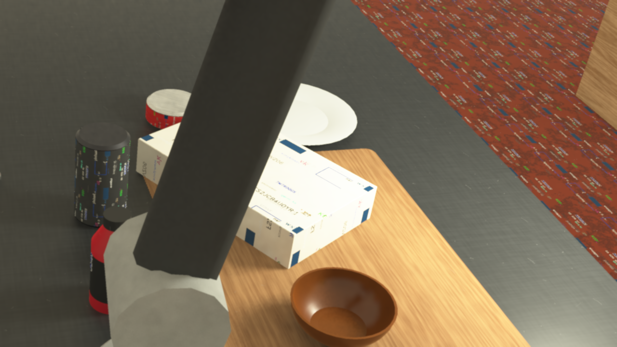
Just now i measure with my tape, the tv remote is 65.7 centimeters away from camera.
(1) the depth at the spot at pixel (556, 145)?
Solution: 317.3 centimeters
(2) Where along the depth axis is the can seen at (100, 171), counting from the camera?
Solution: 107.8 centimeters
